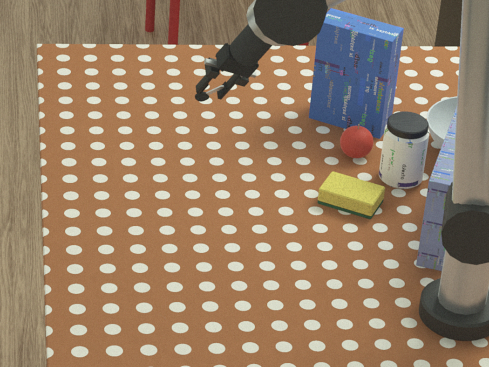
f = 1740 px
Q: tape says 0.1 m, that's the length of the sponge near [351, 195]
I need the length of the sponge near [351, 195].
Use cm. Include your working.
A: Physical size = 10.0 cm, as given
Answer: 10.0 cm
